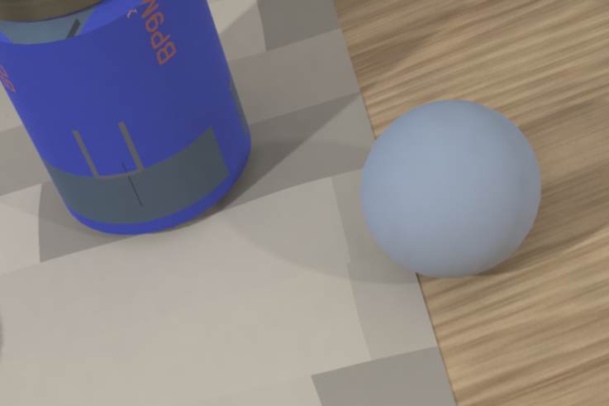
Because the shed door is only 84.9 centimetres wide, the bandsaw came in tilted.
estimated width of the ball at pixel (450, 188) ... 6 centimetres
